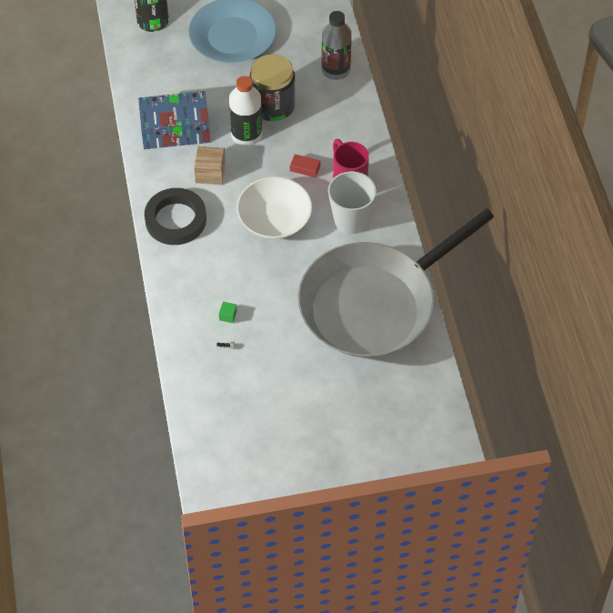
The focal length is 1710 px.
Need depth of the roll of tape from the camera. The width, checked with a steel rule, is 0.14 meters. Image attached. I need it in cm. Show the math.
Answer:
Actual size ≈ 14.0 cm (given)
Endpoints: (145, 216), (206, 216)
Size in pixels = 206 − 145 = 61 px
Distance = focal length × actual size ÷ size in pixels = 1710 × 14.0 ÷ 61 = 392.5 cm
